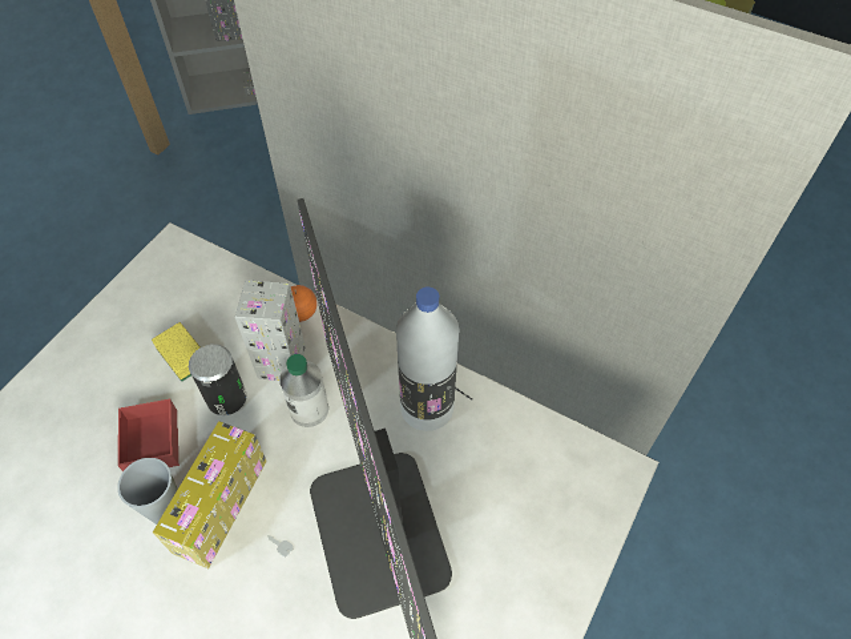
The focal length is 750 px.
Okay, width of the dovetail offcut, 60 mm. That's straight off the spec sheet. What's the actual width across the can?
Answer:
approximately 63 mm
